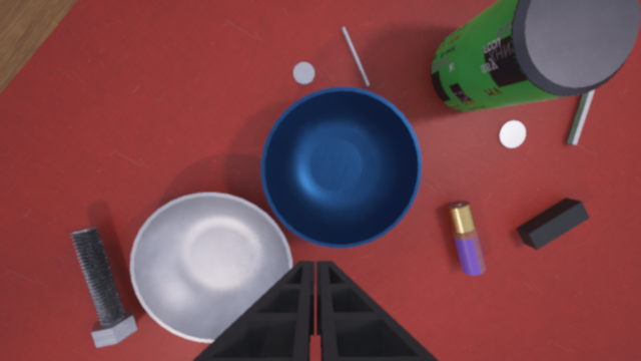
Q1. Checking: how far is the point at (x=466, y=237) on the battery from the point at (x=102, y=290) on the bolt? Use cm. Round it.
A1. 33cm

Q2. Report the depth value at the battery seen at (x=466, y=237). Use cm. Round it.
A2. 27cm

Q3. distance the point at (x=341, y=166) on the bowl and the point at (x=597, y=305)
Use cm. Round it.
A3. 32cm

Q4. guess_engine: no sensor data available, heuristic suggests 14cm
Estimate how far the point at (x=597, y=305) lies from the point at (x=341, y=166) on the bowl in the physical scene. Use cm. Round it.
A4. 32cm

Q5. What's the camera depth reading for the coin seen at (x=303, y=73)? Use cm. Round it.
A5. 25cm

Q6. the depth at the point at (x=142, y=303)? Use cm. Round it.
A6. 25cm

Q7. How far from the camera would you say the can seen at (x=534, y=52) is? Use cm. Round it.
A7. 16cm

